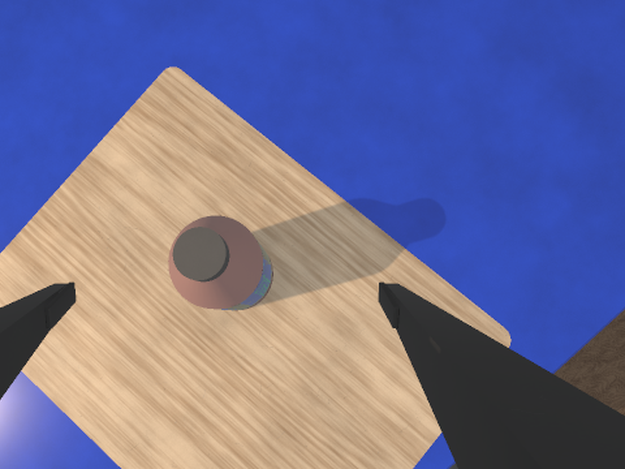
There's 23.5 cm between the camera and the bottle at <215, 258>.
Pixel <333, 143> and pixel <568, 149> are 15.5 cm apart.
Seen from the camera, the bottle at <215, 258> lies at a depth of 23.5 cm.
